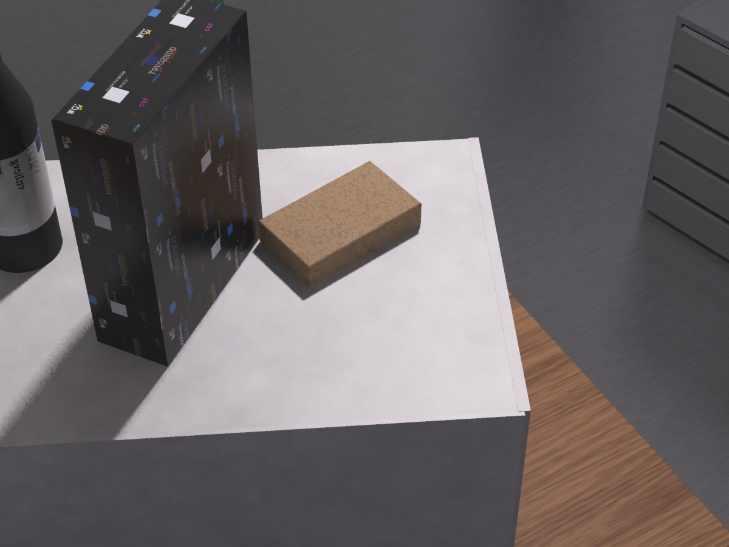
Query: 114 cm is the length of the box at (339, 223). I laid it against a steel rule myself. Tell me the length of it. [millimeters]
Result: 114 cm can't be right. It looks like about 114mm.
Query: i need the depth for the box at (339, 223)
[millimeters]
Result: 1126mm
